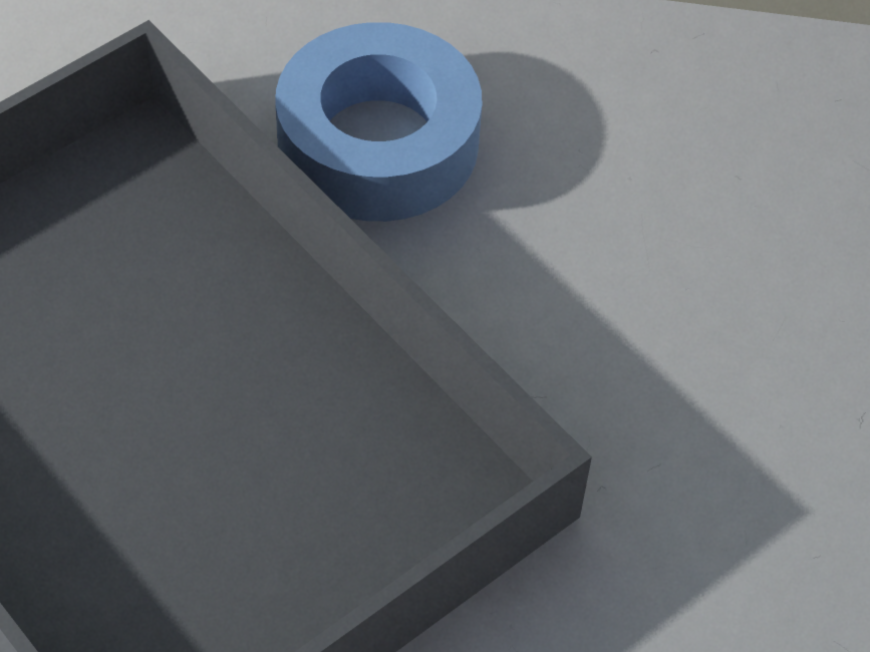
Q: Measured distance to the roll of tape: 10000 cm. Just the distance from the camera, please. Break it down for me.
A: 10000 cm can't be right, so I'll go by the picture.
True size ≈ 5.5 cm
Edge pixels: (276, 121), (480, 121)
Apparent size = 480 − 276 = 204 px
Focal length ≈ 1900 px
Depth = focal length × true size ÷ apparent size = 1900 × 5.5 ÷ 204 = 51.2 cm
